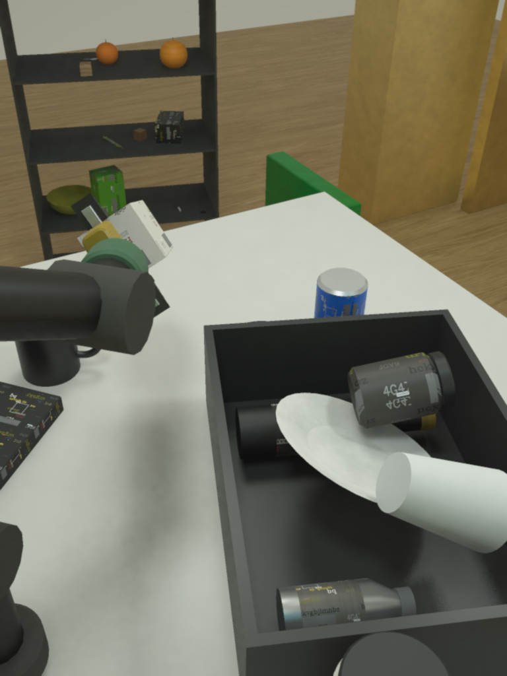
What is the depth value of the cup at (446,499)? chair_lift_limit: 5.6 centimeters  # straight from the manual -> 59 centimeters
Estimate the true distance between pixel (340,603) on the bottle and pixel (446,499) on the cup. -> 13.2 centimeters
